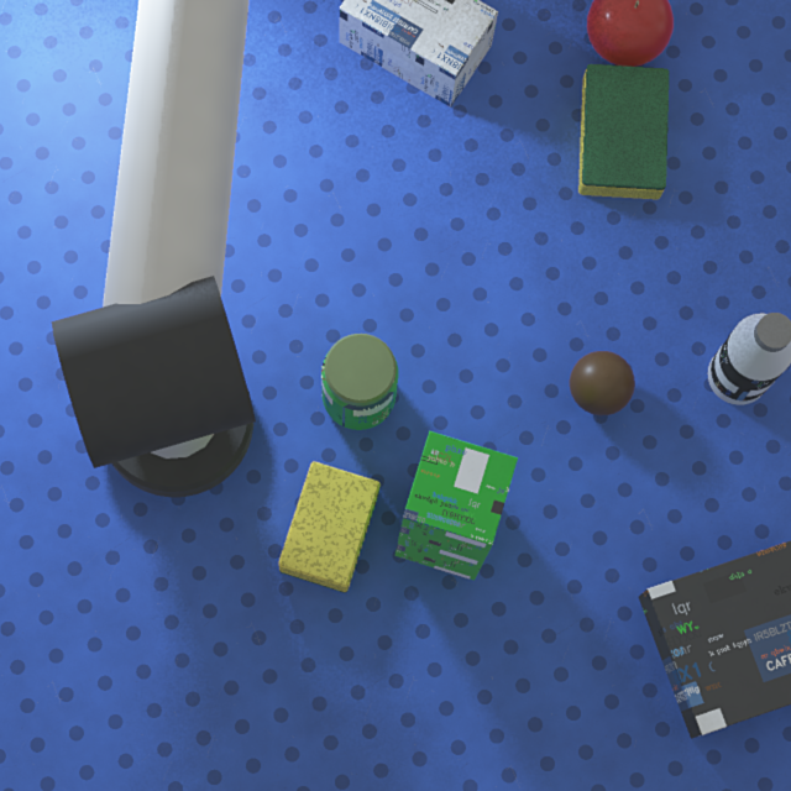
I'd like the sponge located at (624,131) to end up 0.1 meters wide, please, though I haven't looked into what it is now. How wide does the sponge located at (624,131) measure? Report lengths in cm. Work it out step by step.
Distance from the camera: about 179.5 cm
Edge pixels: (582, 130), (667, 133)
Span in the image = sqrt((667 - 582)^2 + (133 - 130)^2) = 85 px
Focal length: about 2010 px
Real span = distance from the camera * span in the image / focal length = 179.5 * 85 / 2010 = 7.6 cm
